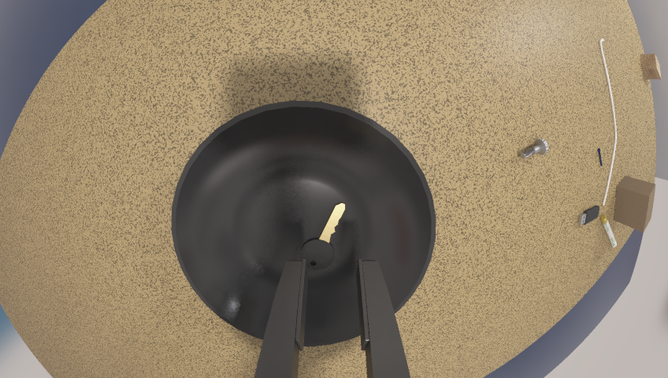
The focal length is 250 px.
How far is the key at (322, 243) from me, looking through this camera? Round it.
16 cm
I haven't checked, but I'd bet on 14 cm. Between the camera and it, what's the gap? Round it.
16 cm
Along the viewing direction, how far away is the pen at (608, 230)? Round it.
20 cm
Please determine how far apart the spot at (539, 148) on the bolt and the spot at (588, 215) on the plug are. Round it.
16 cm
